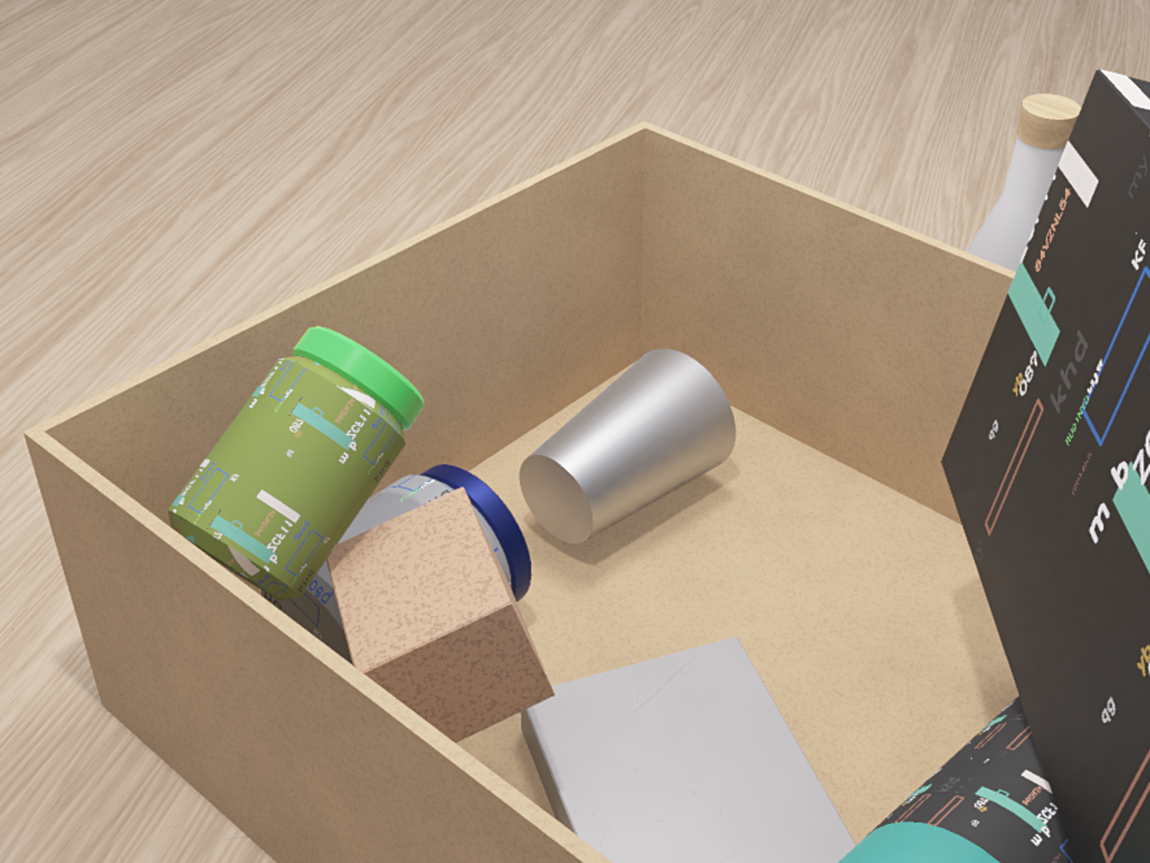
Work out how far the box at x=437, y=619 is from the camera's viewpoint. It's about 573 mm away.
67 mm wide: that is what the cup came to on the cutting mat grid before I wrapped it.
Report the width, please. 67 mm
